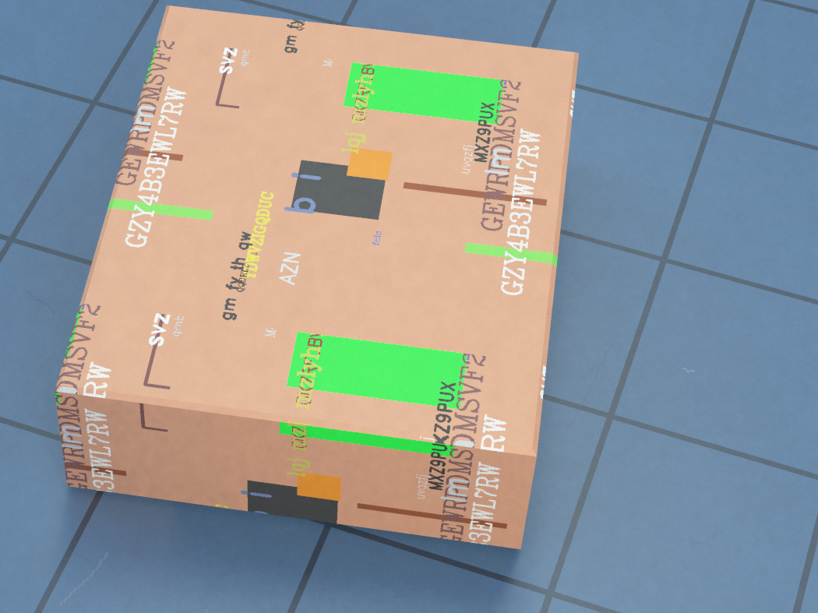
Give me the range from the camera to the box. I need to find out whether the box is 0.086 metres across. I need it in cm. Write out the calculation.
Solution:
Actual span ≈ 7.3 cm
Opposite edges: (99, 238), (552, 301)
Apparent span = sqrt((552 - 99)^2 + (301 - 238)^2) = 457 px
Focal length ≈ 2090 px
Distance from the camera = focal length * actual span / apparent span = 2090 * 7.3 / 457 = 33.4 cm
